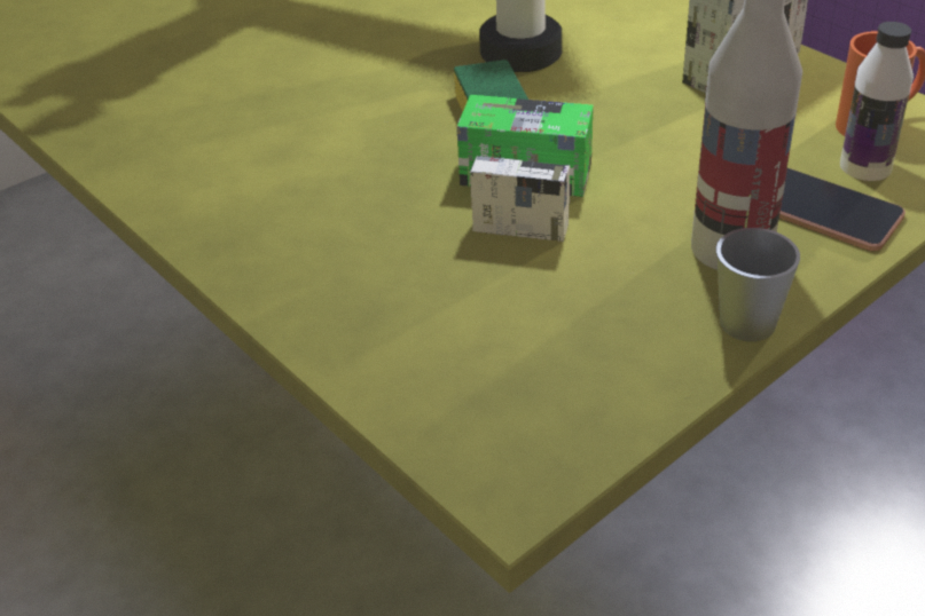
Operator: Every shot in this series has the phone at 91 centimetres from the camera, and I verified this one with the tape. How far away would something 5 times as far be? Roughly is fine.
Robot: 455 centimetres
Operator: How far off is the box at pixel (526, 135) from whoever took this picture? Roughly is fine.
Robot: ~91 centimetres
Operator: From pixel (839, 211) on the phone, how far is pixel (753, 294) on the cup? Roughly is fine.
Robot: ~19 centimetres
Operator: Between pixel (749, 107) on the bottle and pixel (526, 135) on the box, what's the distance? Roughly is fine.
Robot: ~21 centimetres
